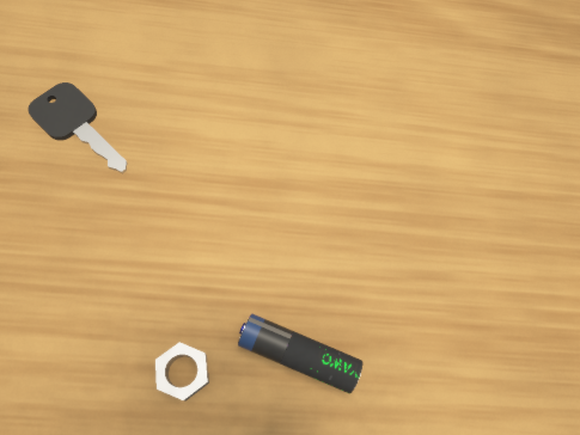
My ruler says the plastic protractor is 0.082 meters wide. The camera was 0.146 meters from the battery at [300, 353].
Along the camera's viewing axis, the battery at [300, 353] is 0.146 meters out.
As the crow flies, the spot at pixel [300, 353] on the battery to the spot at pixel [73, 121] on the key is 0.116 meters.
